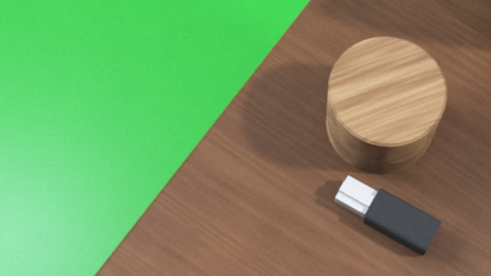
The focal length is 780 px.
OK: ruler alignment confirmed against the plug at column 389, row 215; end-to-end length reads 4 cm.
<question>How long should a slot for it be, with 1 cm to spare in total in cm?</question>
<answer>5 cm.</answer>
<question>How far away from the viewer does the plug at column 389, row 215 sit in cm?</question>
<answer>30 cm.</answer>
